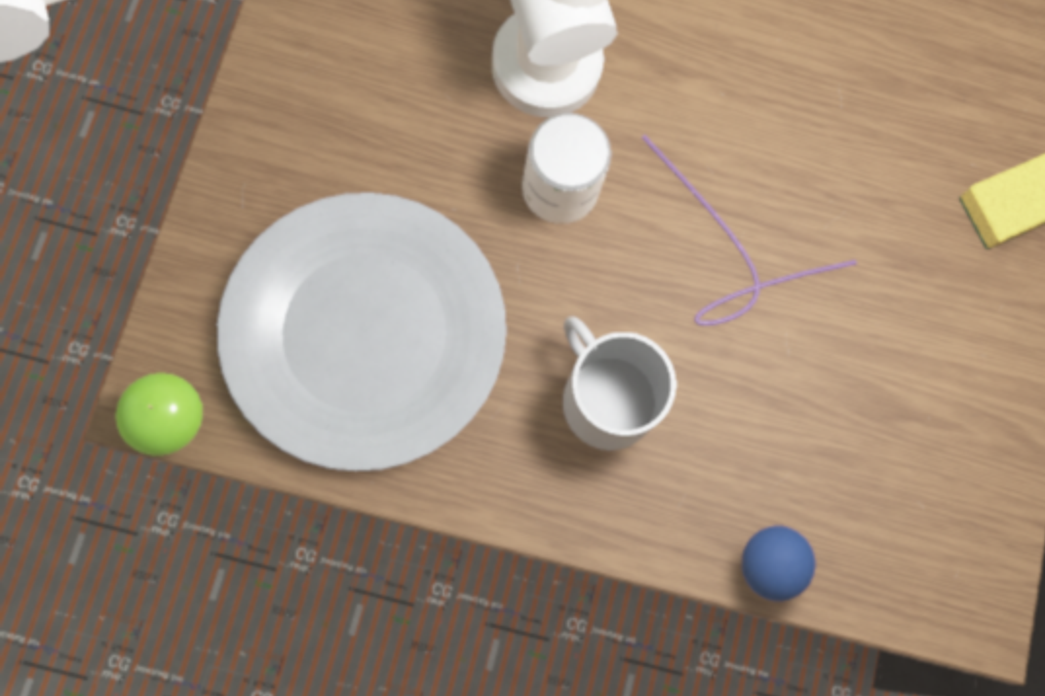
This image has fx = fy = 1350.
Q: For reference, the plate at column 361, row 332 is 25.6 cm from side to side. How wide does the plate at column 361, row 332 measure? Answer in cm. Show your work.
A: True size = 25.6 cm, as given
Answer: 25.6 cm
